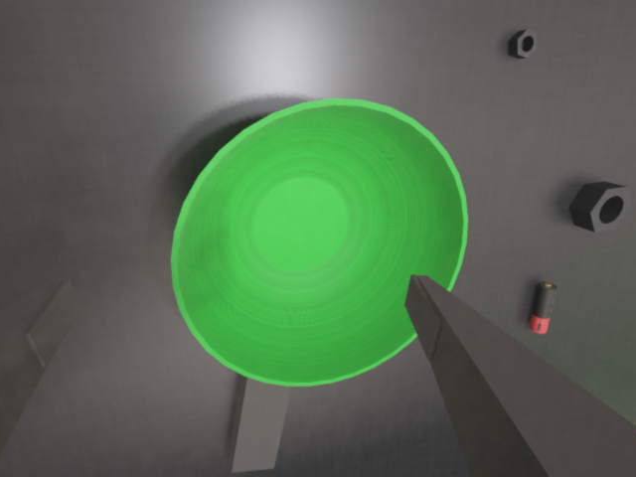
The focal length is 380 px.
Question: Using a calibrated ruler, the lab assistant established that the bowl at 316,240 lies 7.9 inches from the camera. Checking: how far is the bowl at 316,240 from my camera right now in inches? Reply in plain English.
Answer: That's given as 7.9 inches.

